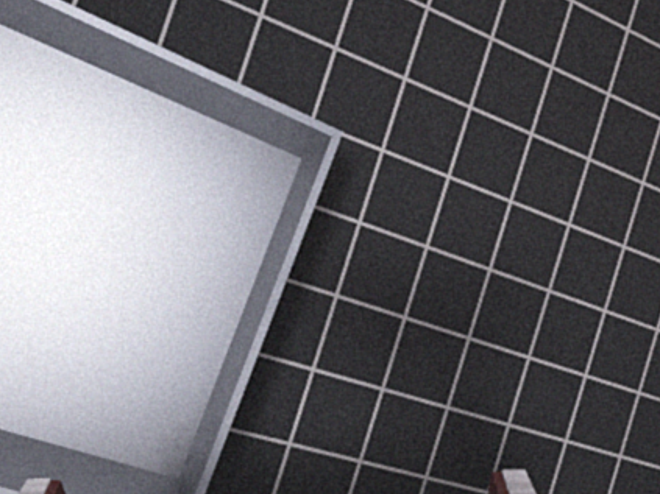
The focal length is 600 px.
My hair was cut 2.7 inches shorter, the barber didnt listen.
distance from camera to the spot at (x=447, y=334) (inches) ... 11.7
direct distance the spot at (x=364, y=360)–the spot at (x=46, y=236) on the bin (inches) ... 5.9
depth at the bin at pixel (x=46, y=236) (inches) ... 9.8
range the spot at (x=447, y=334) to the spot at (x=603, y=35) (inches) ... 7
